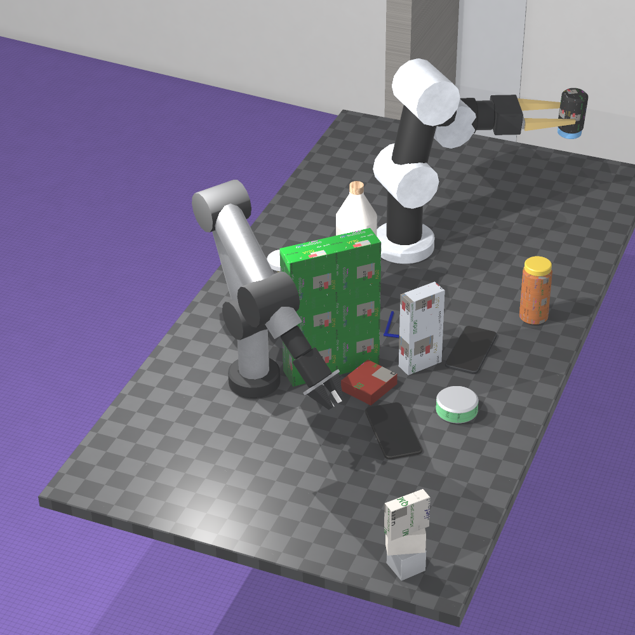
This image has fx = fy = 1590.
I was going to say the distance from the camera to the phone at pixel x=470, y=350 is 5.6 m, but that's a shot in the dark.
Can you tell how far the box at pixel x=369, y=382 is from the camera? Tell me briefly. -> Roughly 3.28 m.
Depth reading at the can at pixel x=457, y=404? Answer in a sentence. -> I'd estimate 3.21 m.
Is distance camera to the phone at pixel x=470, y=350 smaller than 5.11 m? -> yes
